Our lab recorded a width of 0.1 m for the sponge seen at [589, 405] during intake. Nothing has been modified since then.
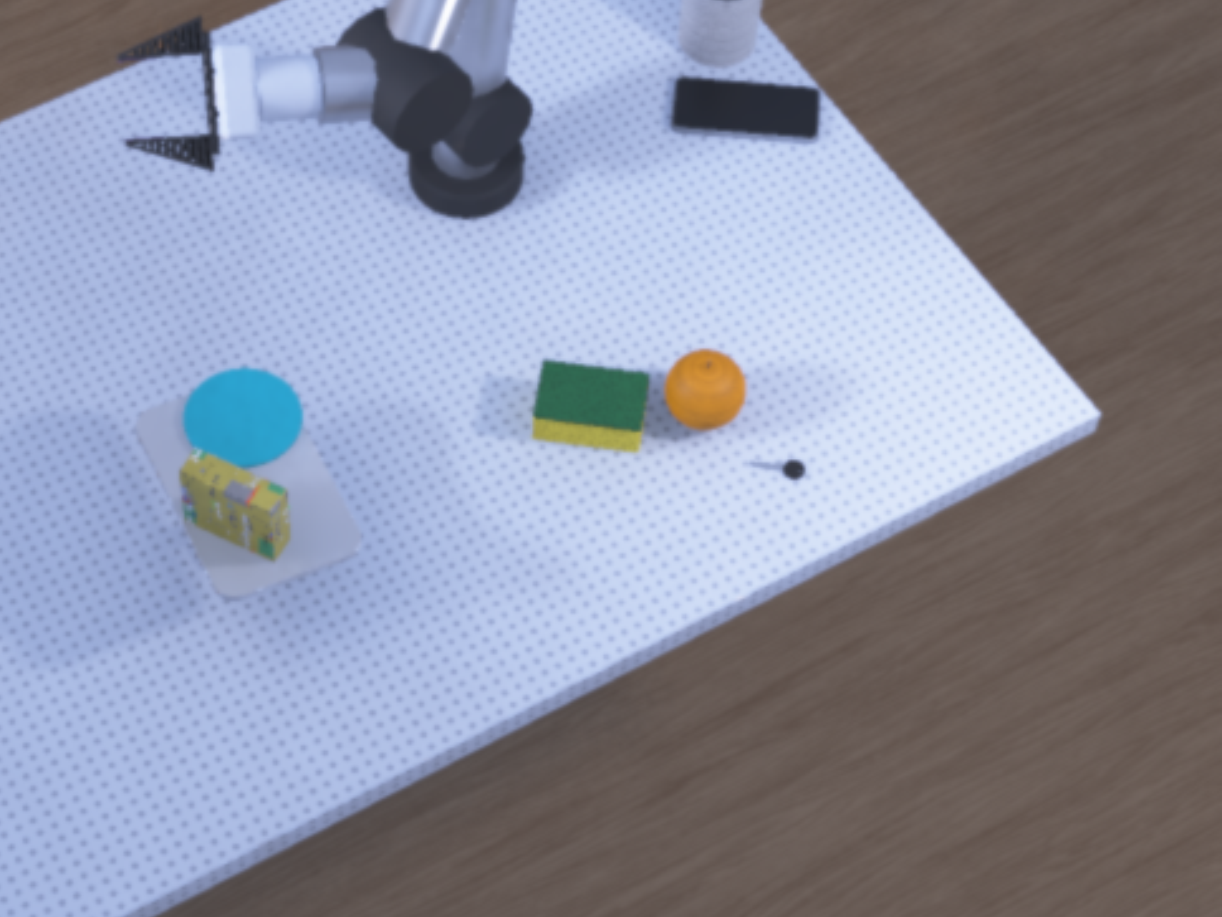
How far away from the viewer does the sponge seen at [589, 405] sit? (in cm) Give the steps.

Real span = 10.0 cm (from the question)
Opposite edges: (535, 399), (645, 413)
Apparent span = √((645 − 535)² + (413 − 399)²) = 111 px
Focal length ≈ 3030 px
Depth = focal length × real span / apparent span = 3030 × 10.0 / 111 = 273.0 cm
